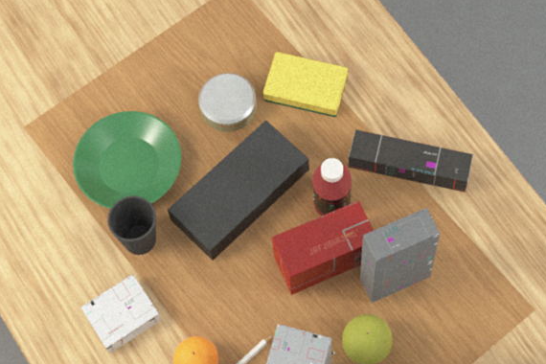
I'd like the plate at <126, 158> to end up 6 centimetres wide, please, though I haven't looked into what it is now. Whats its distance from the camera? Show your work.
Real size ≈ 15.6 cm
Opposite edges: (73, 165), (180, 151)
Size in the image = √((180 − 73)² + (165 − 151)²) = 108 px
Focal length ≈ 1280 px
Depth = focal length × real size ÷ size in the image = 1280 × 15.6 ÷ 108 = 184.9 cm
